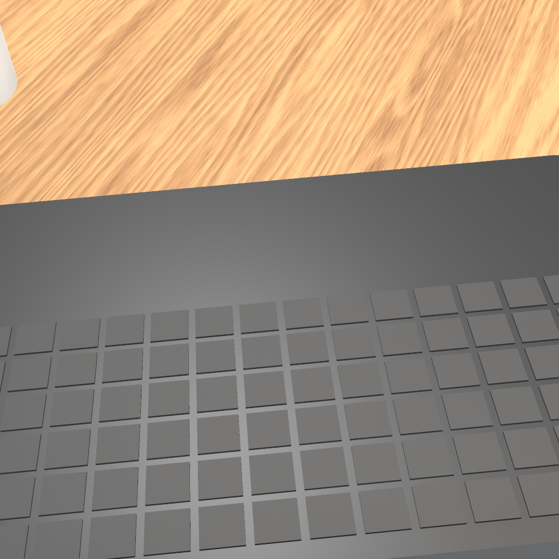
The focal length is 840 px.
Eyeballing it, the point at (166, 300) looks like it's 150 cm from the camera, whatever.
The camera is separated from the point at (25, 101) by 50.6 cm.
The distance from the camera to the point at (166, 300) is 37.1 cm.
